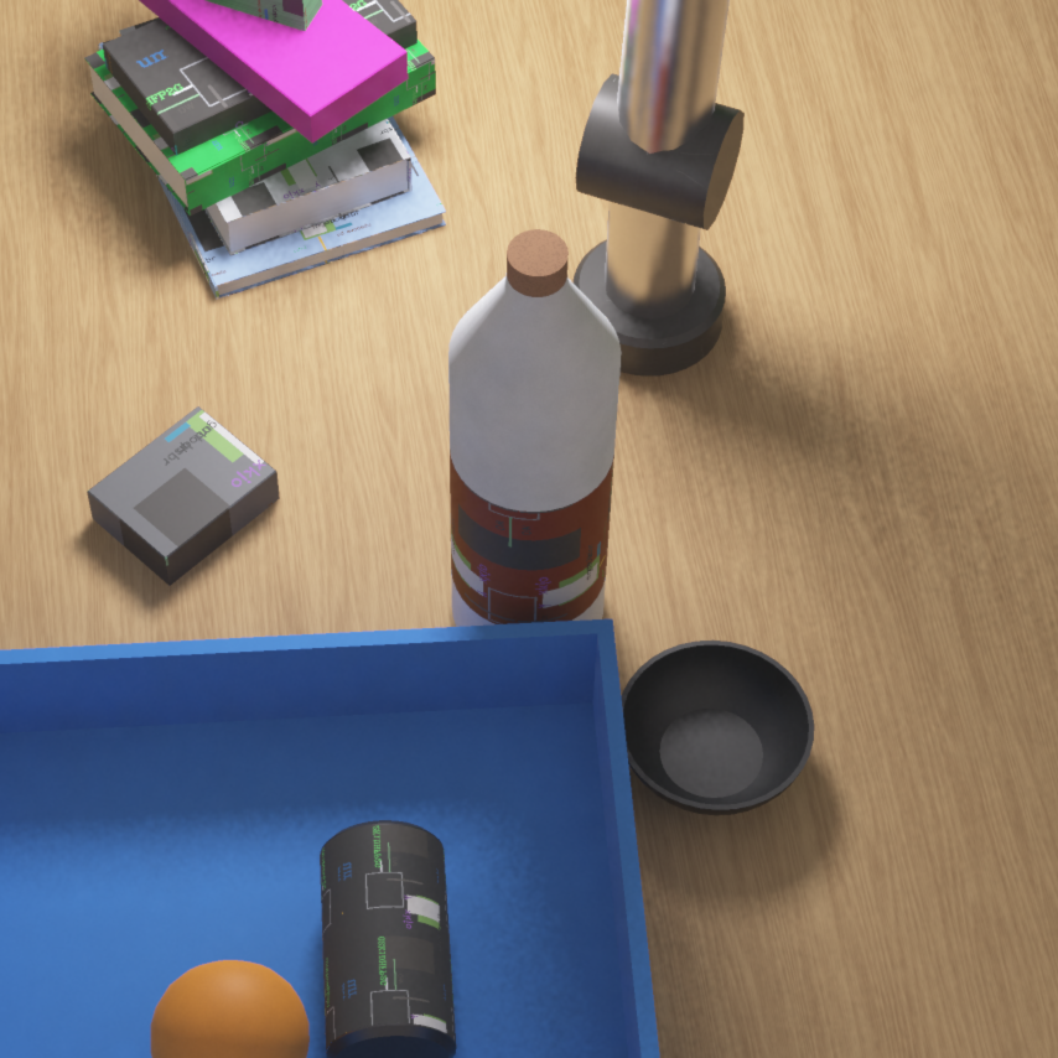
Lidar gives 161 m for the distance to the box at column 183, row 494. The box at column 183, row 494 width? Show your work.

161 m can't be right, so I'll go by the picture.
Depth ≈ 161.5 cm
Edge pixels: (121, 543), (245, 445)
Span in pixels = √((245 - 121)² + (543 - 445)²) = 158 px
Focal length ≈ 2760 px
Physical span = depth × span in pixels / focal length = 161.5 × 158 / 2760 = 9.2 cm
